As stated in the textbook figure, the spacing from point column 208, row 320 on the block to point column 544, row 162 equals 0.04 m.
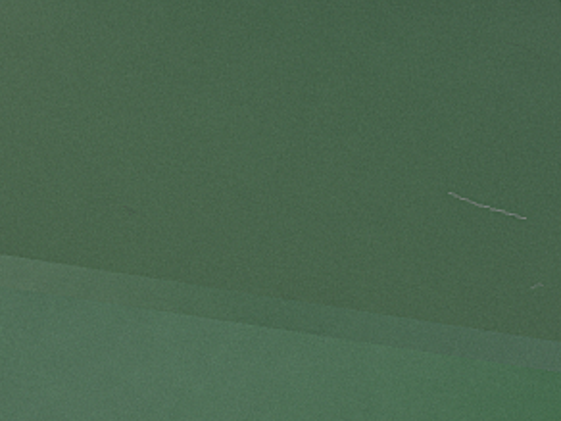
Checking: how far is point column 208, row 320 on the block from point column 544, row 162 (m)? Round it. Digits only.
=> 0.04
